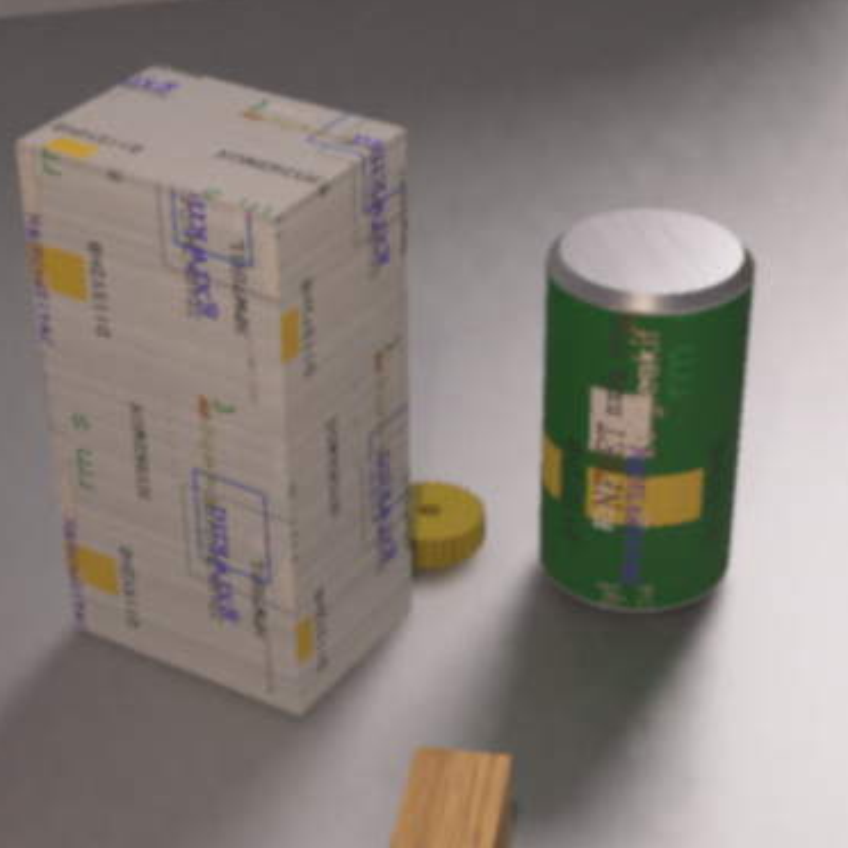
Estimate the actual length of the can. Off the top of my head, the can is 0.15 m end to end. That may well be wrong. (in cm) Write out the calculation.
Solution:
Distance ≈ 72.5 cm
Opposite edges: (640, 612), (651, 211)
Apparent span = √((651 - 640)² + (612 - 211)²) = 401 px
Focal length ≈ 2210 px
Actual span = distance × apparent span / focal length = 72.5 × 401 / 2210 = 13.2 cm
